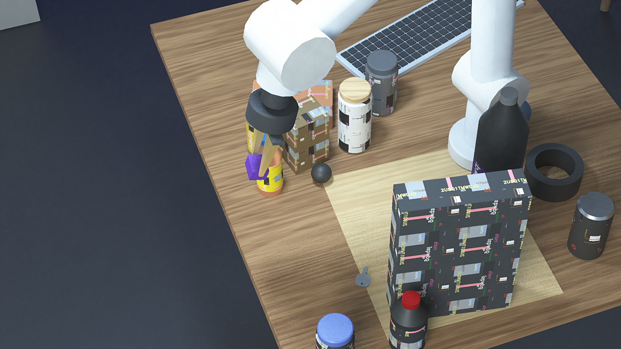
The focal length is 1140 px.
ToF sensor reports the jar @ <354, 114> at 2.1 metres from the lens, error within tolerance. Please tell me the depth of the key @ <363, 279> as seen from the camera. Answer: 1.98 metres
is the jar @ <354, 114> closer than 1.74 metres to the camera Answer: no
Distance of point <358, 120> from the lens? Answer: 2.11 metres
